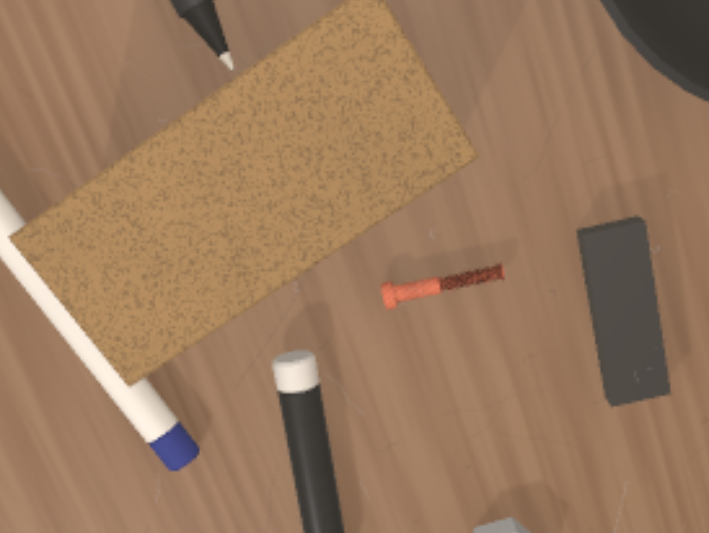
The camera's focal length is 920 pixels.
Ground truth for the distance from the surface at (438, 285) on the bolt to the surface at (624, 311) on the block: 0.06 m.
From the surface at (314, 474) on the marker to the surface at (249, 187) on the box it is 0.11 m.
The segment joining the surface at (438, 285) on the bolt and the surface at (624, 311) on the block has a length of 0.06 m.
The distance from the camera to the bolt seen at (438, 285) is 0.29 m.
